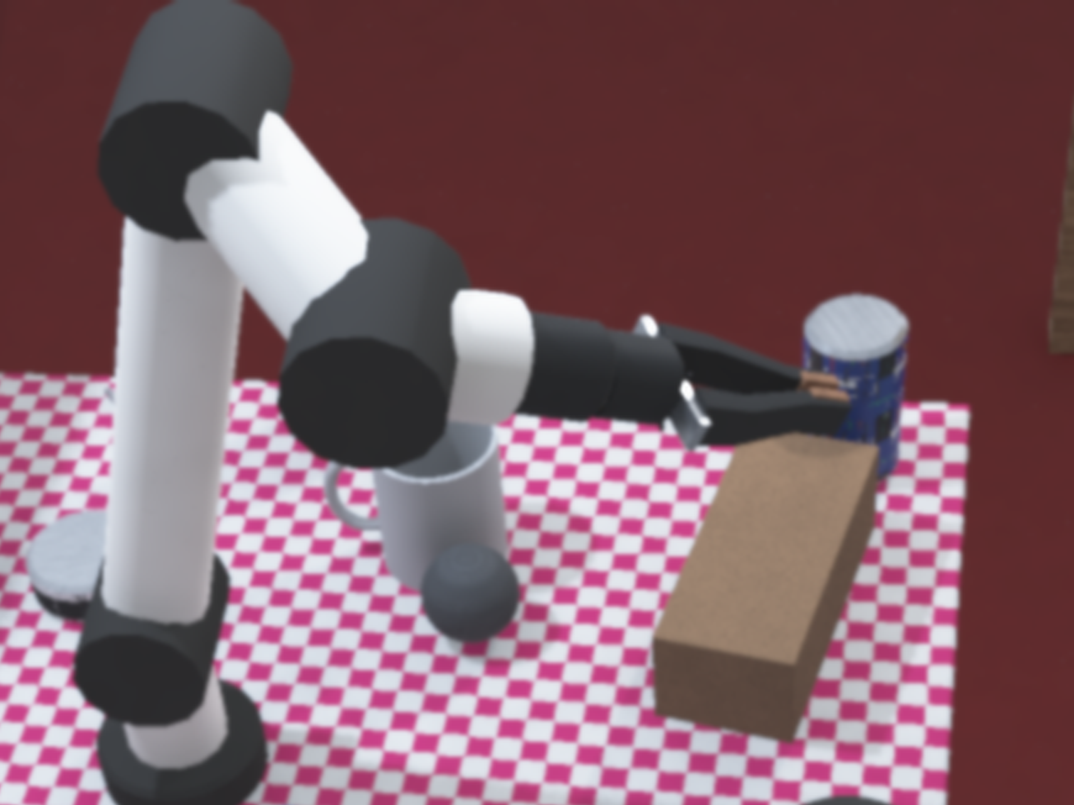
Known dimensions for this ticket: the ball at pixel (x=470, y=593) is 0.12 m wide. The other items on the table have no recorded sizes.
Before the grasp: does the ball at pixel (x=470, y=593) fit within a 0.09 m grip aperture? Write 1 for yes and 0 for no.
0
